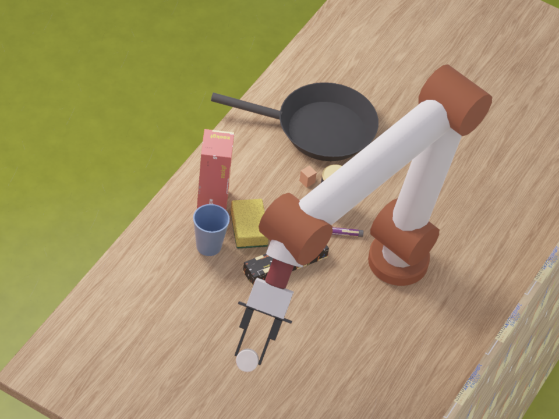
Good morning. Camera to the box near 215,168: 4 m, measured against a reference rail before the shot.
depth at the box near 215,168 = 4 m
